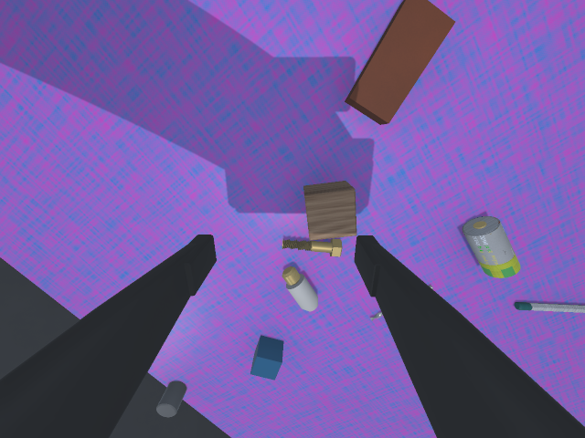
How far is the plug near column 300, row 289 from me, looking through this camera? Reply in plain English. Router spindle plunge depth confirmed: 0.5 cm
Along the camera's viewing axis, the plug near column 300, row 289 is 20.7 cm out.
